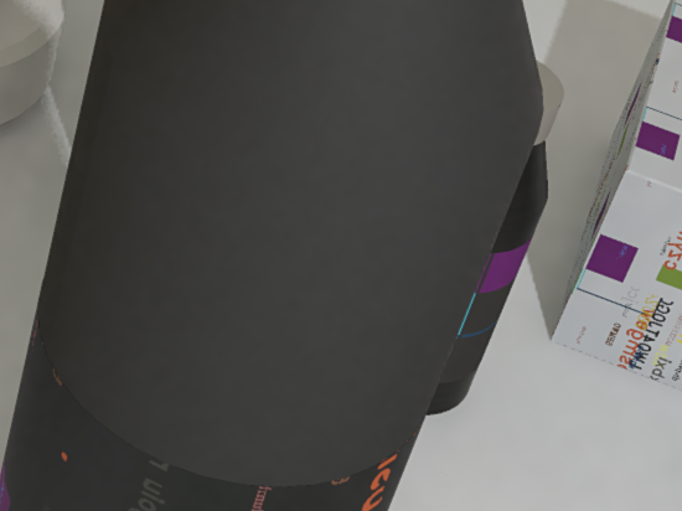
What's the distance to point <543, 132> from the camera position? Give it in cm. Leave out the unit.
62.2

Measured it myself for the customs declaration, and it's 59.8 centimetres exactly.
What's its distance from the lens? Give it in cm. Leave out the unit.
59.8

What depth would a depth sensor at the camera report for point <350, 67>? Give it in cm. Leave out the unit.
35.8

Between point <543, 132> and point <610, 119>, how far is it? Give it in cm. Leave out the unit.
21.2

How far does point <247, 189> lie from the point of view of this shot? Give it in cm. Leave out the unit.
36.4

